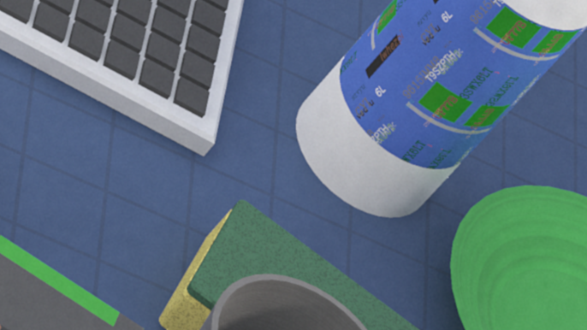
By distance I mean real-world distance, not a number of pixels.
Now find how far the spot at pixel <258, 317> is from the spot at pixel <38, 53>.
Approximately 0.2 metres.

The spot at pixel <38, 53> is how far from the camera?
Approximately 1.93 metres.

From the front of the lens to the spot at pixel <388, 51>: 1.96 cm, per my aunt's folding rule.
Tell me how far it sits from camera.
Roughly 1.96 metres. The 1.96 cm figure must have the wrong number or unit.

